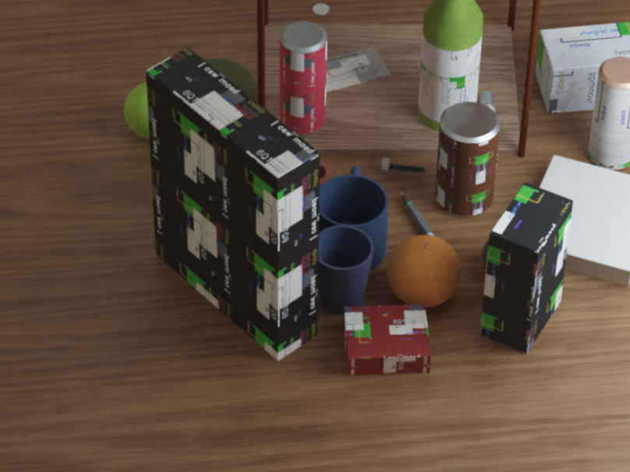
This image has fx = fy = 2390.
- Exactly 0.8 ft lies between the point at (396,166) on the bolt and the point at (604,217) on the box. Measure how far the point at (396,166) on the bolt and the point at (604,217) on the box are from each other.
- It's 0.8 ft, as stated.
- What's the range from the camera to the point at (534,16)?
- It's 8.4 ft away.
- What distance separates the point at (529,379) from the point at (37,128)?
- Straight line: 2.2 ft.
